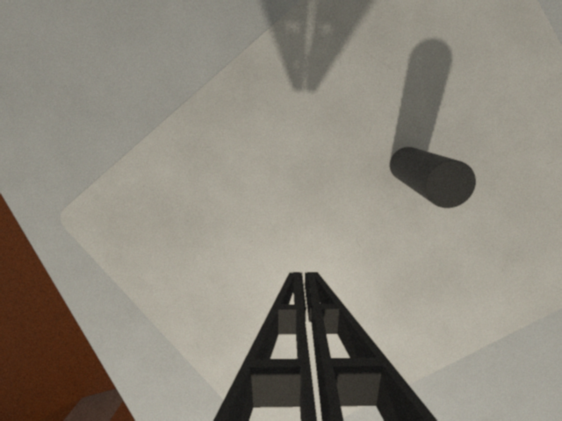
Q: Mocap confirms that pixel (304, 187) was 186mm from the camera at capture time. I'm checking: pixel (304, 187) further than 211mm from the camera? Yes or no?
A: no
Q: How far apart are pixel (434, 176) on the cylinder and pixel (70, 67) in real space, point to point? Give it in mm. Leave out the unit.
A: 192
